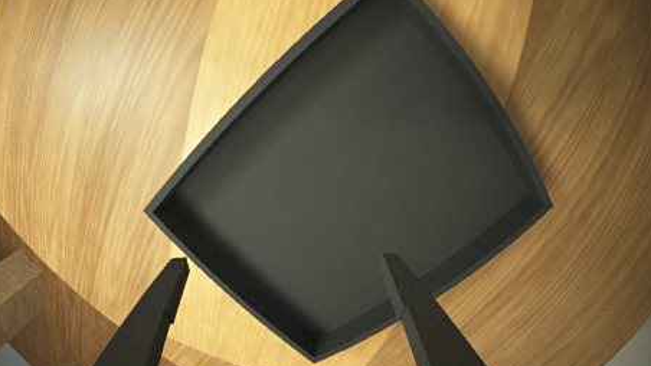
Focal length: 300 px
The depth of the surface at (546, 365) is 11.9 inches.
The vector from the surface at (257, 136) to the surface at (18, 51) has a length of 13.1 inches.
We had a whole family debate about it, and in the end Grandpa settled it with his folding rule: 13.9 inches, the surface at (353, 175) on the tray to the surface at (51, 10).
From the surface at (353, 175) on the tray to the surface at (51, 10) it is 13.9 inches.
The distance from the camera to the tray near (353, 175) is 8.9 inches.
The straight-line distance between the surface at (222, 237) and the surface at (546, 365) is 18.4 inches.
